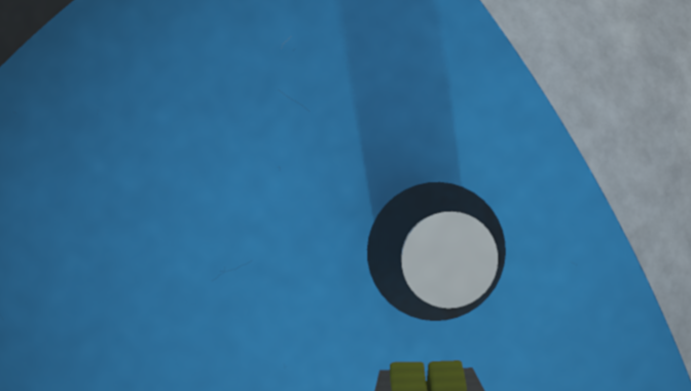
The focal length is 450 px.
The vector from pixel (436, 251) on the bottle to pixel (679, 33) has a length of 118.6 centimetres.
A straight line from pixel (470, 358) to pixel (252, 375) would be 14.9 centimetres long.
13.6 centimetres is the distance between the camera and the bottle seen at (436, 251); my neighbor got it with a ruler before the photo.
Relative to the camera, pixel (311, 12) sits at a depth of 30.8 centimetres.
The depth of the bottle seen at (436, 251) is 13.6 centimetres.
